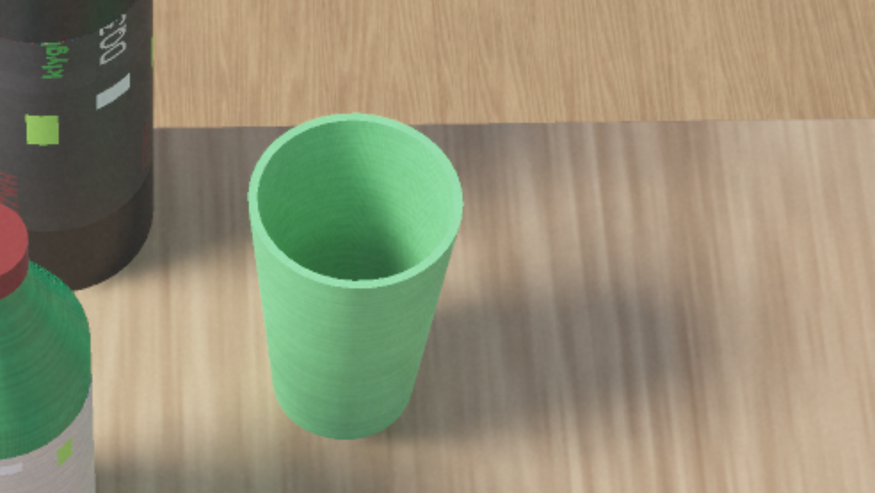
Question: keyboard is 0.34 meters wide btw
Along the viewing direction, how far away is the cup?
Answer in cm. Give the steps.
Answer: Real size ≈ 6.3 cm
Opposite edges: (258, 276), (443, 276)
Size in the image = 443 - 258 = 185 px
Focal length ≈ 3750 px
Distance = focal length × real size / size in the image = 3750 × 6.3 / 185 = 127.7 cm
